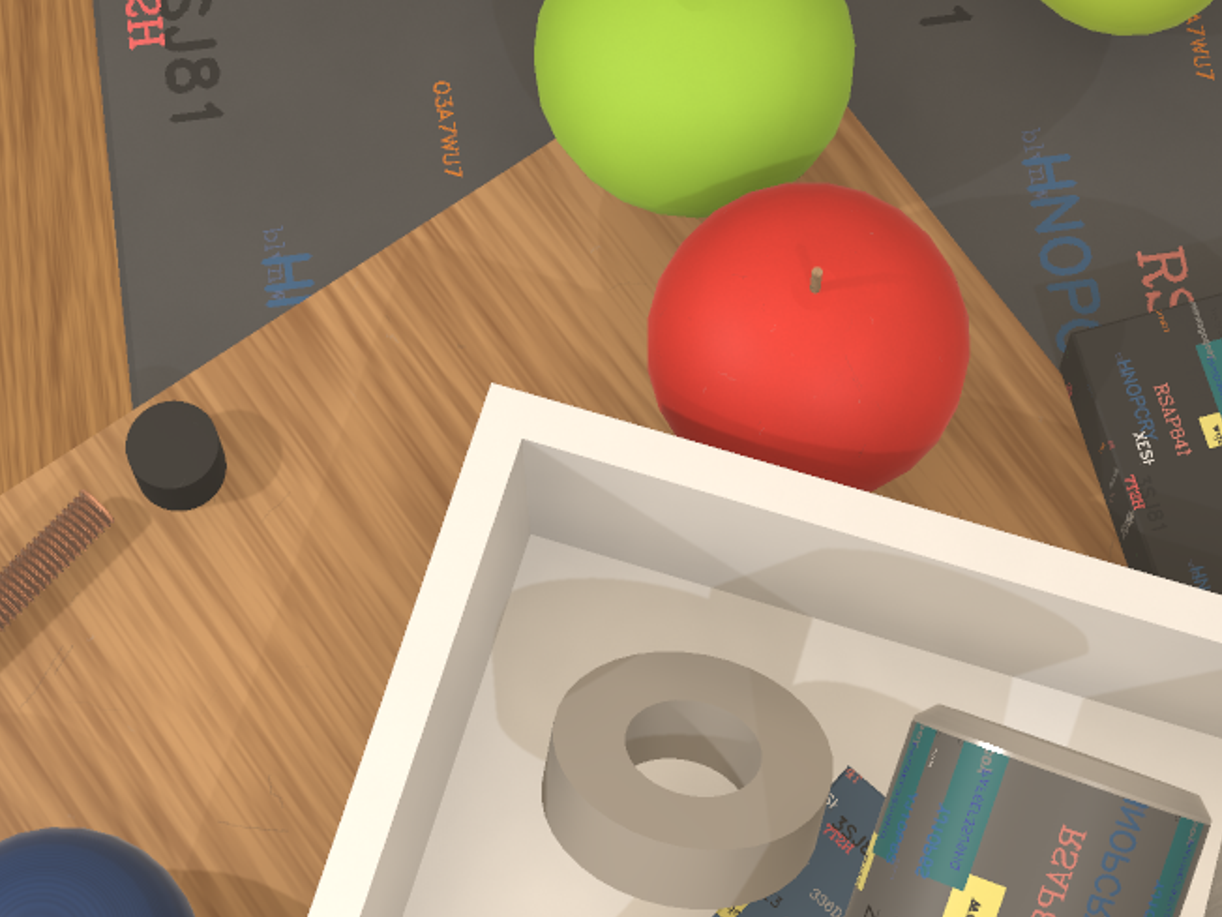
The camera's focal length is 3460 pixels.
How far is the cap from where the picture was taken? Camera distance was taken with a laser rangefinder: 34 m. Roughly 33.7 inches. The 34 m figure must have the wrong number or unit.
